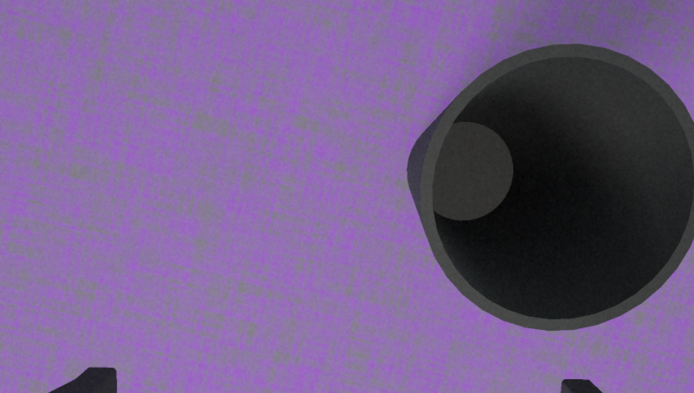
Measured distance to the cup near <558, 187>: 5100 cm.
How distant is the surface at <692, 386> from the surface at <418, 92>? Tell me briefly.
They're about 19.1 cm apart.
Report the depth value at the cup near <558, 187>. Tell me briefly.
Roughly 17.1 cm. The 5100 cm figure must have the wrong number or unit.
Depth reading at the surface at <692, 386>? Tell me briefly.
Close to 22.2 cm.
